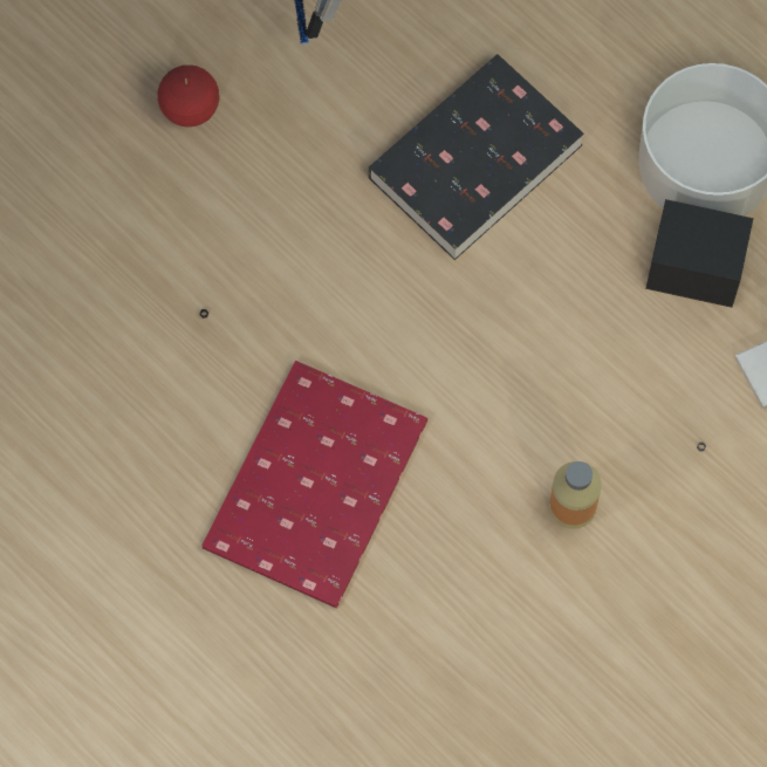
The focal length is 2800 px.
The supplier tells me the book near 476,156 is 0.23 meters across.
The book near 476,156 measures 0.23 meters across.
